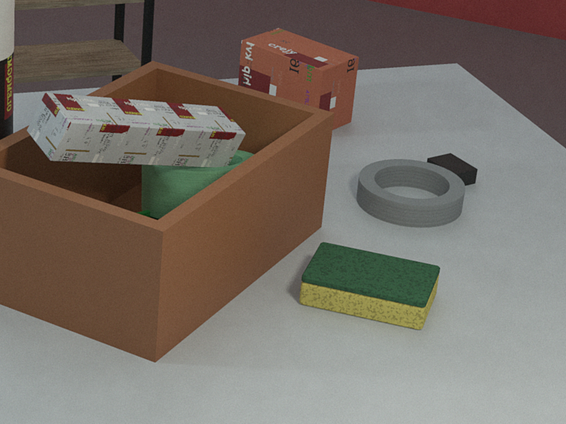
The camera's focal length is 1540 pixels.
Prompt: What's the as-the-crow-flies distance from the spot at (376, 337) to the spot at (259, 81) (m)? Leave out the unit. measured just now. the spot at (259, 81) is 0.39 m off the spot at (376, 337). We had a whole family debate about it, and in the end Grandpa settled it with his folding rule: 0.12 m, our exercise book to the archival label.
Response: 0.39

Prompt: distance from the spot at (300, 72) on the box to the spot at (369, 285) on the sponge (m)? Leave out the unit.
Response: 0.32

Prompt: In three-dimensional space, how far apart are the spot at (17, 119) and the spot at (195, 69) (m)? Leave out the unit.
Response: 2.05

